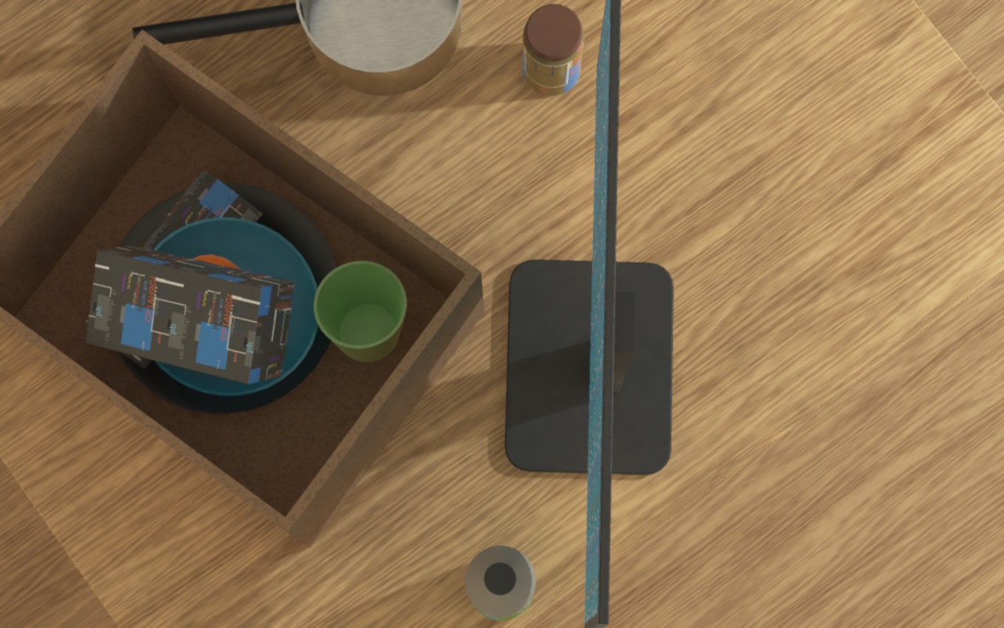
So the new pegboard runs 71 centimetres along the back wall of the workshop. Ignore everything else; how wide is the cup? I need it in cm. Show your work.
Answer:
Depth ≈ 206.8 cm
Edge pixels: (329, 273), (397, 341)
Size in the image = sqrt((397 - 329)^2 + (341 - 273)^2) = 96 px
Focal length ≈ 2110 px
True size = depth * size in the image / focal length = 206.8 * 96 / 2110 = 9.4 cm
